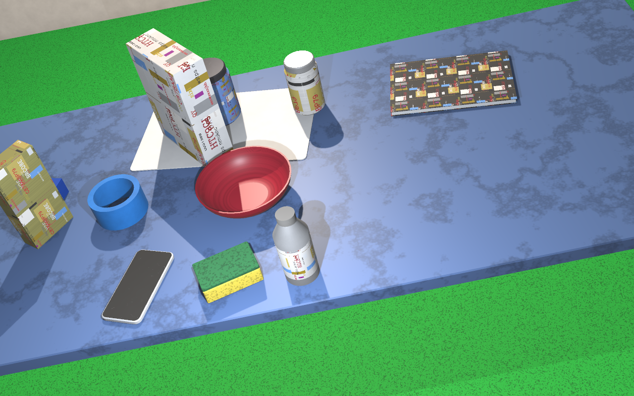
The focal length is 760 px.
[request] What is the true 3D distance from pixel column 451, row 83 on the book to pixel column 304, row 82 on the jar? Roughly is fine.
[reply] Looks like 29 cm.
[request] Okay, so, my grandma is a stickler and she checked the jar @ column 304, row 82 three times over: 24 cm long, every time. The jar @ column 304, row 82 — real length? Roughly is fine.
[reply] It's 24 cm long.
